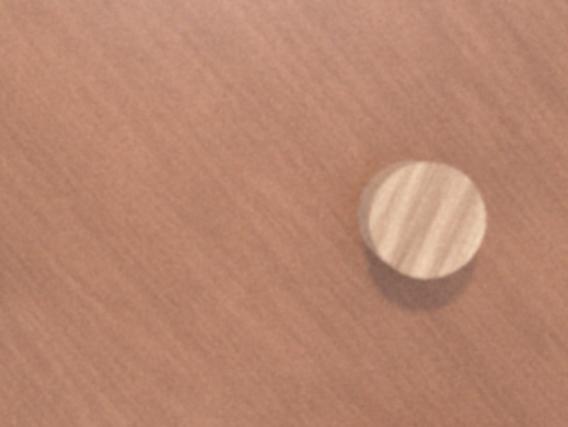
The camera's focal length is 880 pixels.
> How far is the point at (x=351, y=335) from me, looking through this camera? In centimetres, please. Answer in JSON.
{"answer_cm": 29.7}
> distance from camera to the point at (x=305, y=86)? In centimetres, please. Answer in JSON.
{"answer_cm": 29}
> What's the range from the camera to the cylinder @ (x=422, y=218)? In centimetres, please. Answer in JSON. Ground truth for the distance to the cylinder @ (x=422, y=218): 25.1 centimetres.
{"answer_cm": 25.1}
